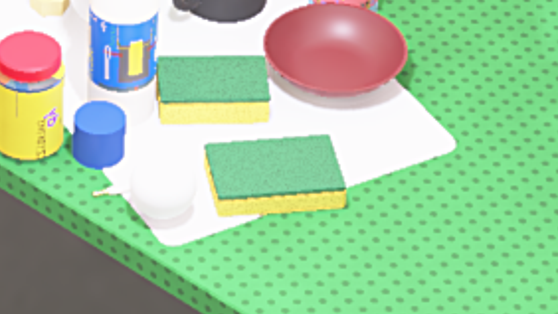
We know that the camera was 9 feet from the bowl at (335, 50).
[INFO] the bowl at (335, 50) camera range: 9 feet
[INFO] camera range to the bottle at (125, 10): 8 feet
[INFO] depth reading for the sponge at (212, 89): 9 feet
